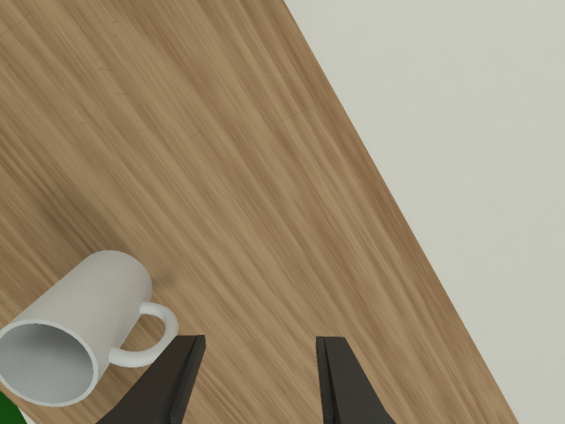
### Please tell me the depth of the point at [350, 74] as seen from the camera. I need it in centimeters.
27.5 cm

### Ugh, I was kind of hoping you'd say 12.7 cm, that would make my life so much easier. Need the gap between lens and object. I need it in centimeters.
27.5 cm

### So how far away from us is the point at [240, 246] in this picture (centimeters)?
31.8 cm

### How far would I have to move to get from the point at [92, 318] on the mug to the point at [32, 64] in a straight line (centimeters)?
19 cm

